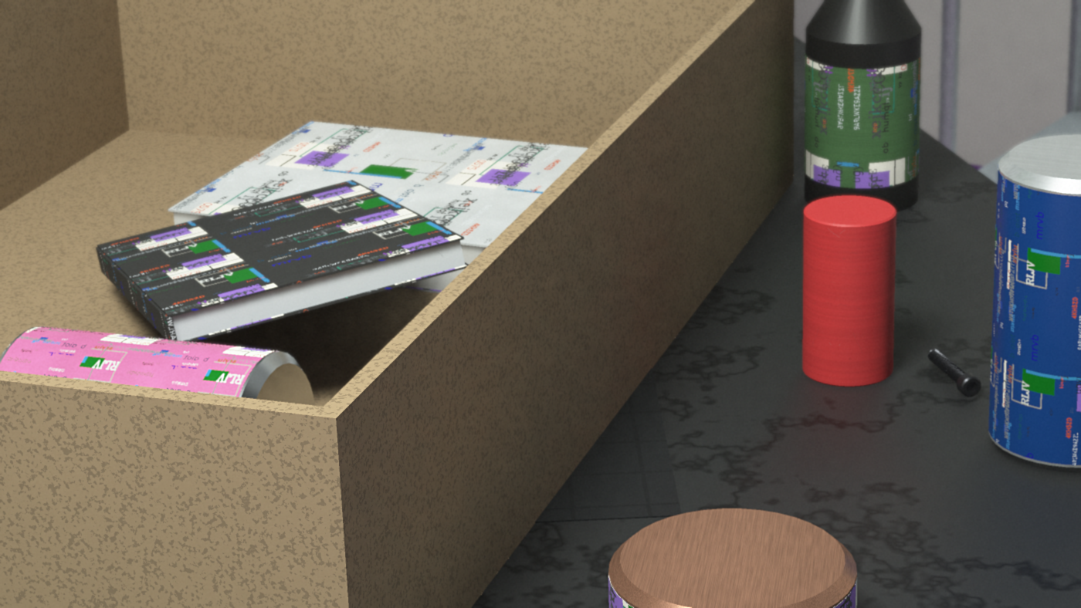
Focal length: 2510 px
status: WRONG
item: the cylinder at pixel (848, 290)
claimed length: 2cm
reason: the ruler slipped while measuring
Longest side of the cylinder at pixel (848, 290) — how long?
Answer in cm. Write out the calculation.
Distance from the camera ≈ 107.9 cm
Opposite edges: (846, 386), (850, 195)
Apparent size = √((850 - 846)² + (386 - 195)²) = 191 px
Actual size = distance from the camera · apparent size / focal length = 107.9 · 191 / 2510 = 8.2 cm
